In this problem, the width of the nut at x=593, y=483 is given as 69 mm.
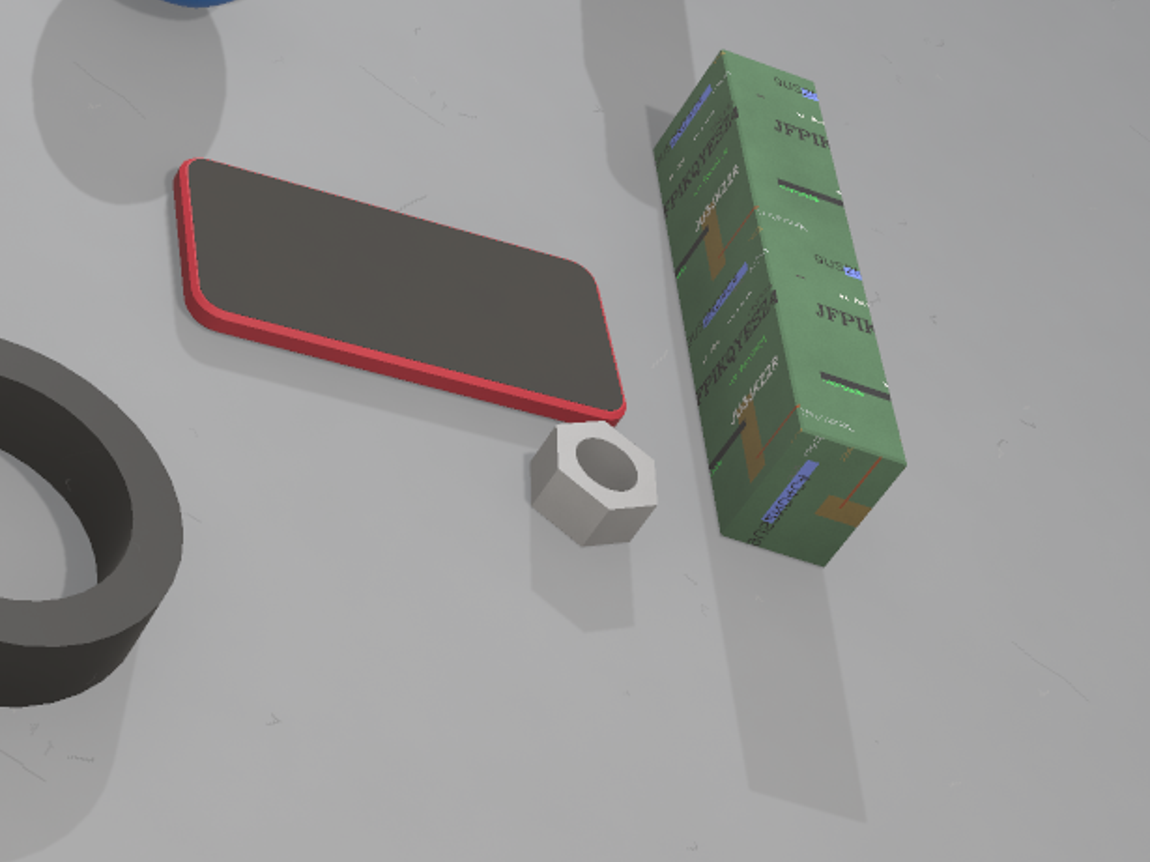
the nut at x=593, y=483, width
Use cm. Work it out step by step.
Real size = 6.9 cm (given)
So the width is 6.9 cm.
